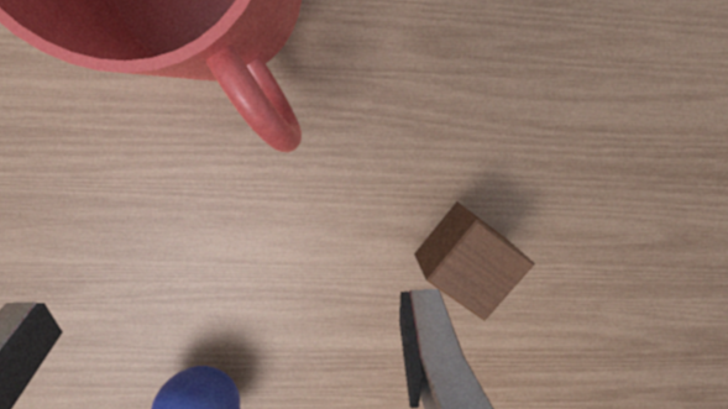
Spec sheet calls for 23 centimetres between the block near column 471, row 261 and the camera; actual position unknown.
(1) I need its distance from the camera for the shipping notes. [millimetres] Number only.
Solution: 189
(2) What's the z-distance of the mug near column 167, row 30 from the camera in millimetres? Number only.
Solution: 188
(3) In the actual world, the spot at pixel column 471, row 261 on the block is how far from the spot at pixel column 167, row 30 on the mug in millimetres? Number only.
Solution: 166
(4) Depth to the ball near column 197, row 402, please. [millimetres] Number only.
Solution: 200
